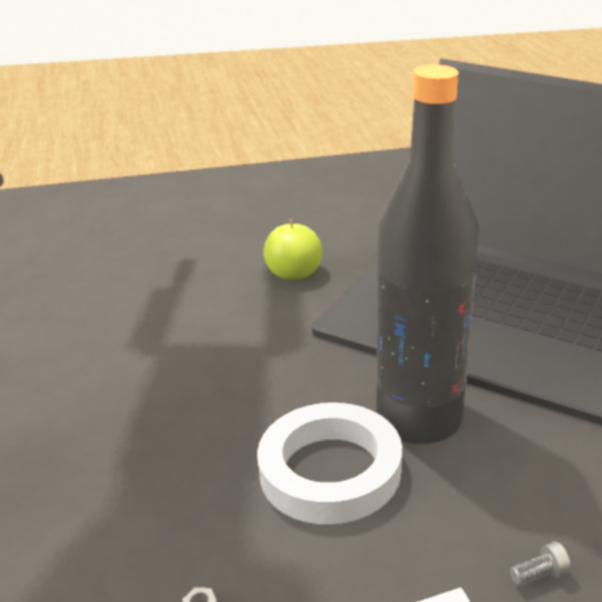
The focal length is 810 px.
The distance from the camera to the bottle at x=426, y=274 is 59.1 cm.
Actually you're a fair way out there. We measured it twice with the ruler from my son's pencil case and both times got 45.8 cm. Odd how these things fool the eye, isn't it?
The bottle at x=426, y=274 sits 45.8 cm from the camera.
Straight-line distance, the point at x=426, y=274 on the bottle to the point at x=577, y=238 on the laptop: 27.4 cm.
